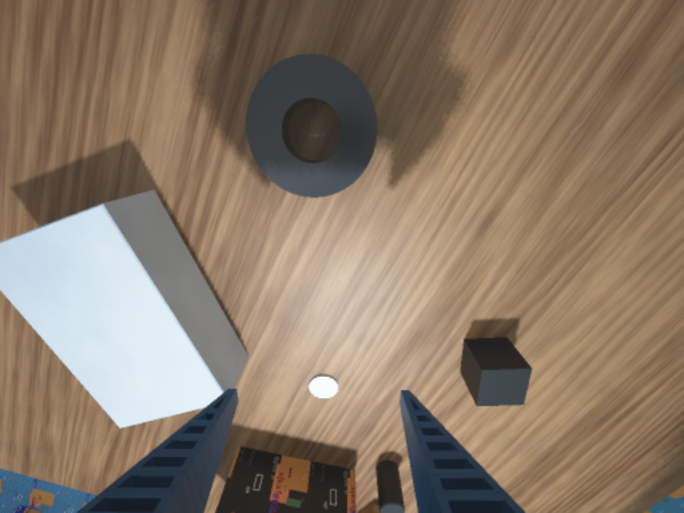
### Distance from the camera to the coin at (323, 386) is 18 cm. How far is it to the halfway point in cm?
9

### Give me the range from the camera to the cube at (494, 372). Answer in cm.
14.4

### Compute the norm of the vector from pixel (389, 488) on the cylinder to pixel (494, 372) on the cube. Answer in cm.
11.3

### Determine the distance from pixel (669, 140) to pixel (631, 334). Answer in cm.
10.3

